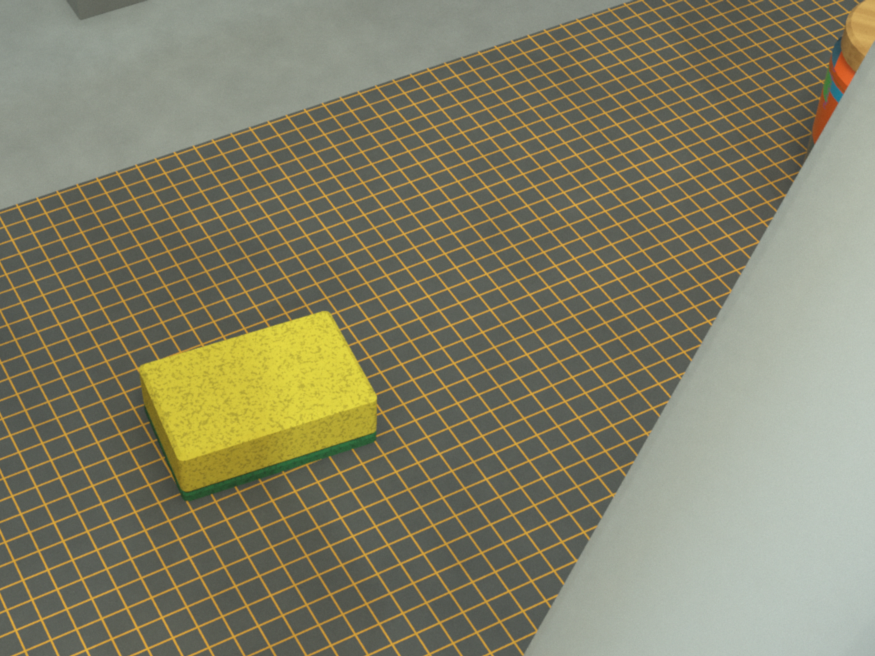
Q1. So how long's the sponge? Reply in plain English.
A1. Maybe 3.8 inches.

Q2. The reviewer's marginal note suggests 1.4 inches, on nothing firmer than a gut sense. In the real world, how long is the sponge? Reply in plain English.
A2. 3.8 inches or so.

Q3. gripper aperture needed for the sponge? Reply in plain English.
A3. I'd say 2.6 inches.

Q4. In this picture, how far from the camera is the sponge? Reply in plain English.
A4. I'd say 28.6 inches.

